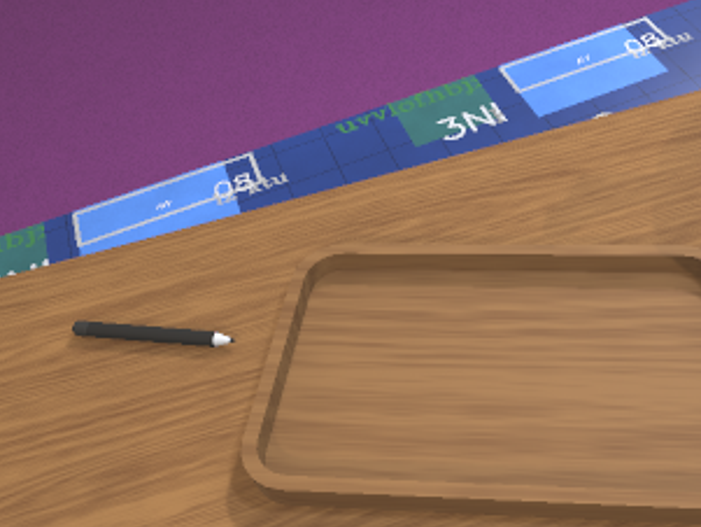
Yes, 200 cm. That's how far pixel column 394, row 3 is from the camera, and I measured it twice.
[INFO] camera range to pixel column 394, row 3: 200 cm
